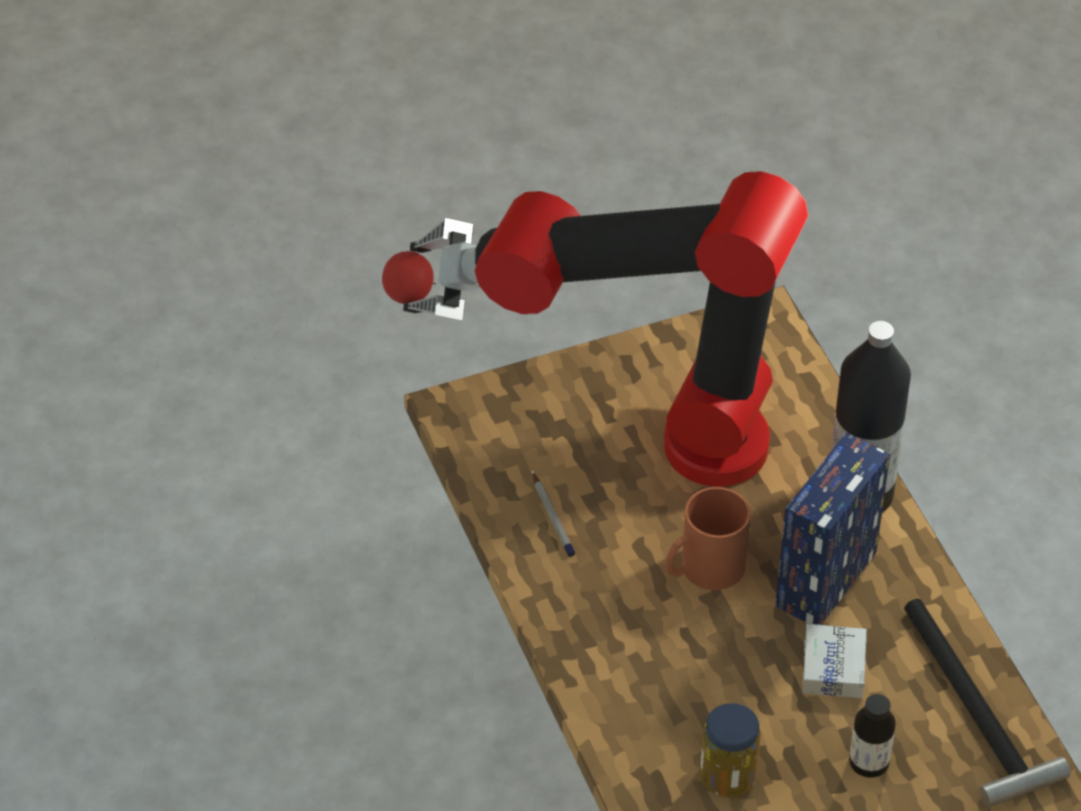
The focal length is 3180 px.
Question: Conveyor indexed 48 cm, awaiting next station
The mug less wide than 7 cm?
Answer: No

